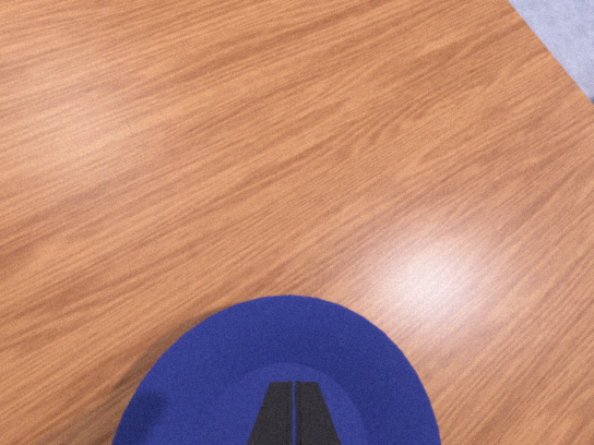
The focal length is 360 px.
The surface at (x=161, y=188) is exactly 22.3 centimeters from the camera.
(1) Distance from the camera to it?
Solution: 22.3 centimeters
